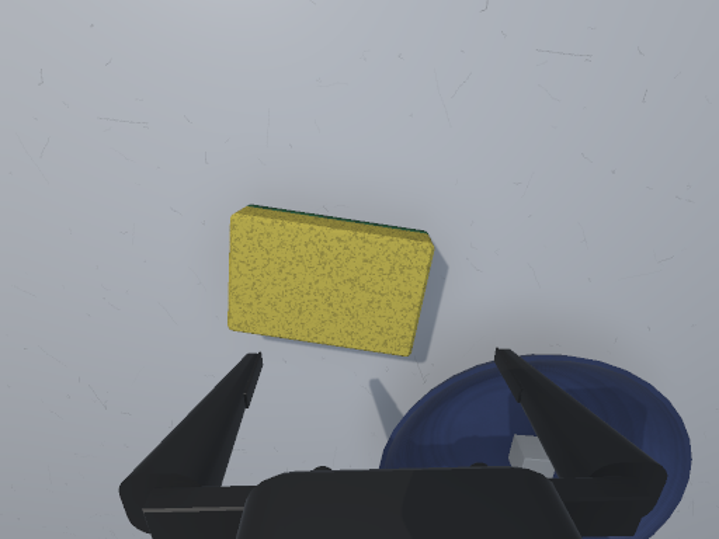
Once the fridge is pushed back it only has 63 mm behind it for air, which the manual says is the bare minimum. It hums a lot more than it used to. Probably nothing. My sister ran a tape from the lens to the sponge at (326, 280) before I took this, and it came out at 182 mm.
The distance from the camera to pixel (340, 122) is 181 mm.
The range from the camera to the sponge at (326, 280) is 182 mm.
